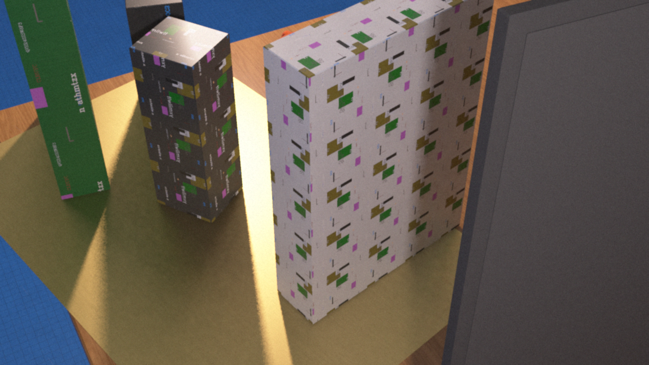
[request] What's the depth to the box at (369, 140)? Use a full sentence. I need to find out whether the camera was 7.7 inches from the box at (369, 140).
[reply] The distance between the lens and the box at (369, 140) is 28.1 inches.
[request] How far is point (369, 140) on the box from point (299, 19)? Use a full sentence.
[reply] A straight line from point (369, 140) on the box to point (299, 19) would be 74.9 inches long.
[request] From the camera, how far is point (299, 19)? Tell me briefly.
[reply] The depth of point (299, 19) is 100.6 inches.
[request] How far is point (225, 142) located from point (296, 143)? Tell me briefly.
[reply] Point (225, 142) and point (296, 143) are 8.8 inches apart.
